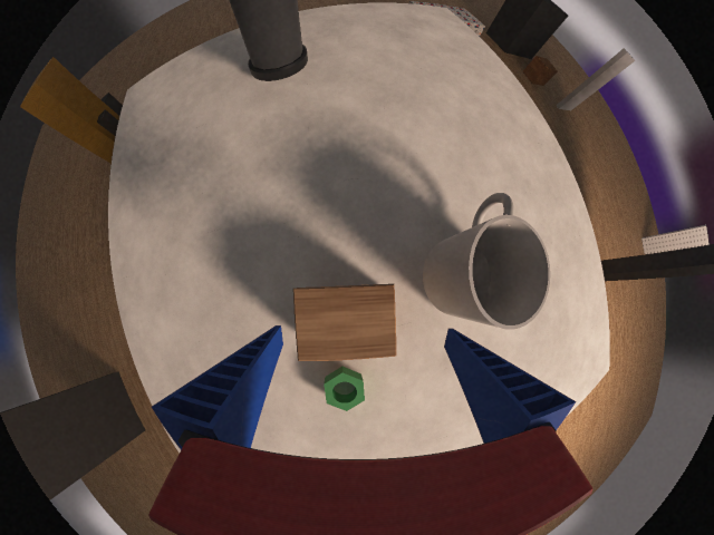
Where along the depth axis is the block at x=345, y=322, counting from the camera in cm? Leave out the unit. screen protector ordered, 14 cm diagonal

17.2

